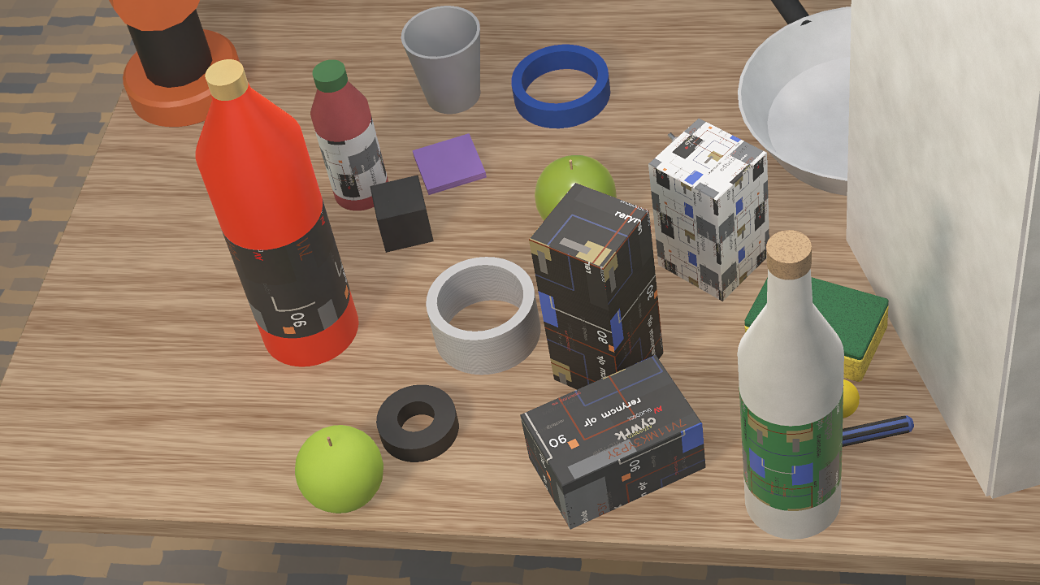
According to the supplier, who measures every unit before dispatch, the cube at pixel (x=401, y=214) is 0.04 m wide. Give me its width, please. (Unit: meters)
0.04 m
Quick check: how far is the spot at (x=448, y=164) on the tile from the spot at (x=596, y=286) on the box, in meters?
0.32 m
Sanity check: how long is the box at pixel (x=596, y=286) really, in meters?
0.14 m
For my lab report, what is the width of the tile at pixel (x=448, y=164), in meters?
0.05 m
